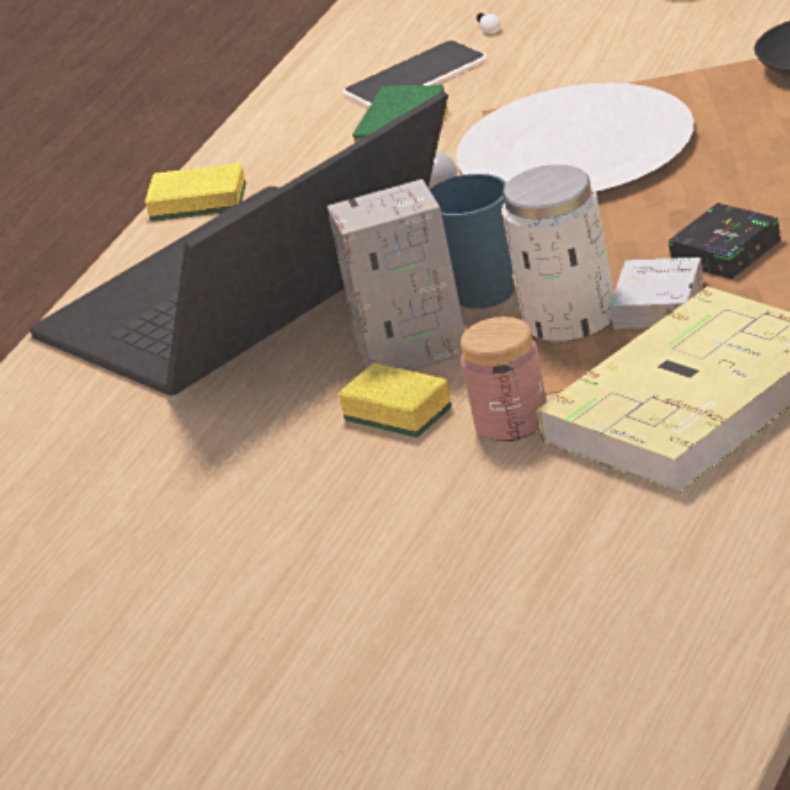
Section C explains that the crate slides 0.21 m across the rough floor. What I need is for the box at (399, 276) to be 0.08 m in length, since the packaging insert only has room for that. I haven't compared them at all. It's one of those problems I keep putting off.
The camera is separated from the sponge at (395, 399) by 2.74 m.
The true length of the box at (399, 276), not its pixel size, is 0.17 m.
